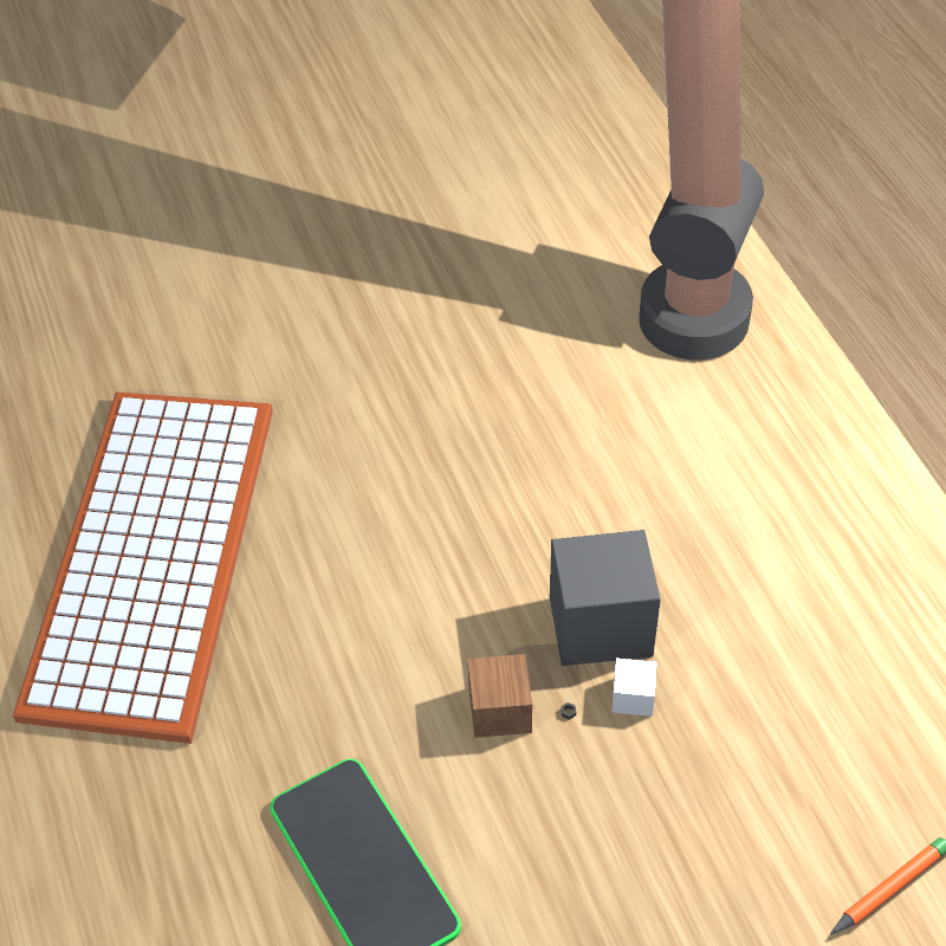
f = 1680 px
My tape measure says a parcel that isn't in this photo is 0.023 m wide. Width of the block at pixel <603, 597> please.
0.07 m
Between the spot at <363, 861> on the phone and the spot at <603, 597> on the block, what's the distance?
0.236 m
